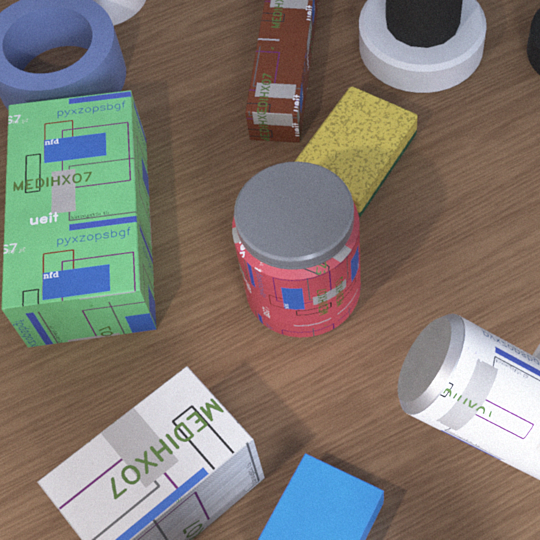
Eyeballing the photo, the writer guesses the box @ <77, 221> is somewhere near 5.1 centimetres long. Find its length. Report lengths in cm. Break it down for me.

Depth: about 76.0 cm
Edge pixels: (67, 98), (80, 339)
Apparent span = sqrt((80 - 67)^2 + (339 - 98)^2) = 241 px
Focal length: about 980 px
True span = depth * apparent span / focal length = 76.0 * 241 / 980 = 18.7 cm
